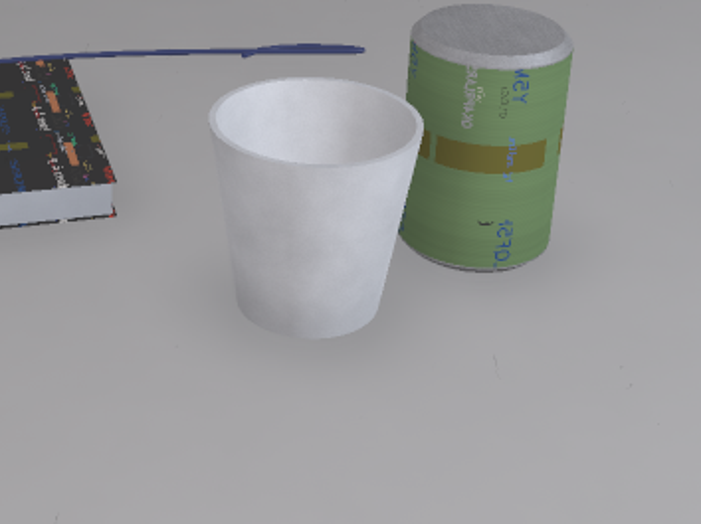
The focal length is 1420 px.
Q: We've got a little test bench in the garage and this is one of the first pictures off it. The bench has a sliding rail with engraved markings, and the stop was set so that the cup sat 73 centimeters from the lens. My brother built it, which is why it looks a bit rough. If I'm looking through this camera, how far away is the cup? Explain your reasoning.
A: Distance = 73.0 cm (from the question)
Answer: 73.0 cm
